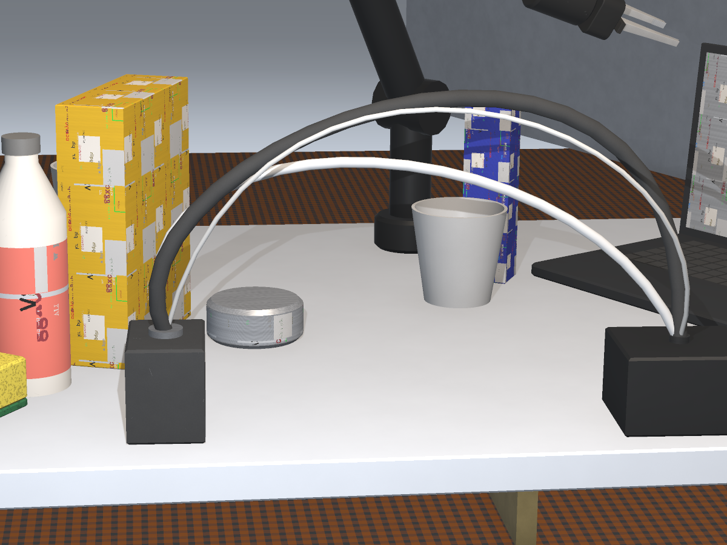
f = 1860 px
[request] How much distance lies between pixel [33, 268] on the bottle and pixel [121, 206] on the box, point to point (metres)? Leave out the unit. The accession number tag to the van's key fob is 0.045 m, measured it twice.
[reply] 0.1
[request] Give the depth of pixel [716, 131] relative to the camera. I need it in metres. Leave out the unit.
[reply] 1.94
